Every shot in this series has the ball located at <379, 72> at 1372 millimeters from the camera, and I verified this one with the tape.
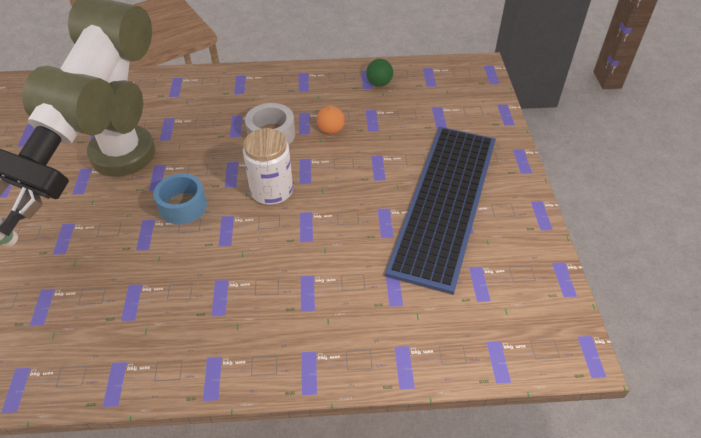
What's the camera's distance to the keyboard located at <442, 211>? 1147 millimeters
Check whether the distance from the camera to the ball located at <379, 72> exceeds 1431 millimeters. No
